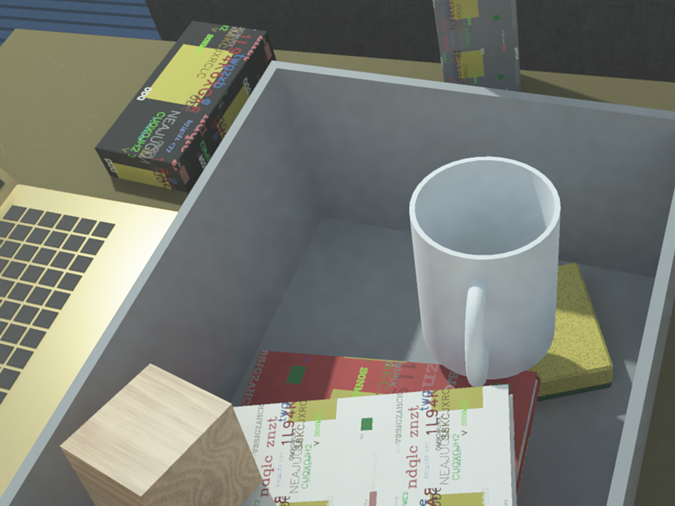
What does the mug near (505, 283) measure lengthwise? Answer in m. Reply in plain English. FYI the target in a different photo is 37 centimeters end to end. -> The overall length of the mug near (505, 283) works out to 0.136 m.
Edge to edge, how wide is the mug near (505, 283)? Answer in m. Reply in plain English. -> The width of the mug near (505, 283) is 0.083 m.
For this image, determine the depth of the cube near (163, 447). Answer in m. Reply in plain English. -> The depth of the cube near (163, 447) is 0.456 m.
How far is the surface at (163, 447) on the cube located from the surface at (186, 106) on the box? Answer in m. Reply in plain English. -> Going straight from the surface at (163, 447) on the cube to the surface at (186, 106) on the box covers 0.461 m.
